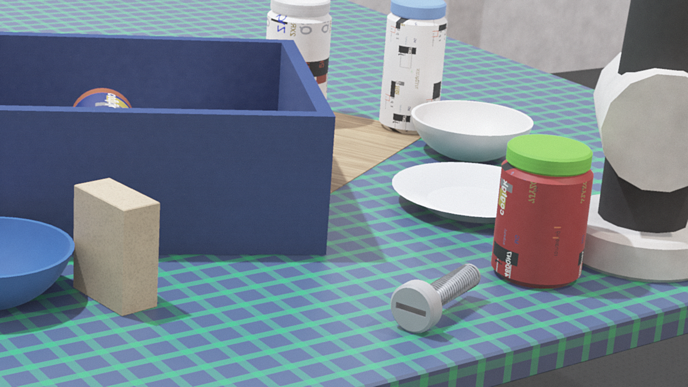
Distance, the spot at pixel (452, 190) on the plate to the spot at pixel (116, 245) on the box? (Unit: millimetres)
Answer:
425 millimeters
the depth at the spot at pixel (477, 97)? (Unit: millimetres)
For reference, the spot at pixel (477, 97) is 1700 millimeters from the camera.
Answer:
1700 millimeters
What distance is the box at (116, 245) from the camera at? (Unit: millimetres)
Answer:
1053 millimeters
